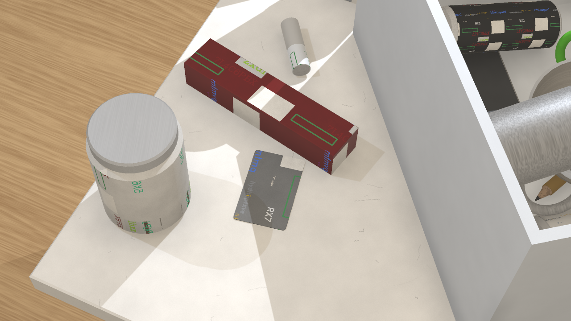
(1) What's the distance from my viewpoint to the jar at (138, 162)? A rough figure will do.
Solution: about 74 cm
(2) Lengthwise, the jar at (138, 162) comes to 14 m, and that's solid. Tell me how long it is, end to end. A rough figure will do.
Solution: About 14 cm, going by the photo. Is 14 m a typo?
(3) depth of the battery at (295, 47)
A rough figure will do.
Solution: about 95 cm
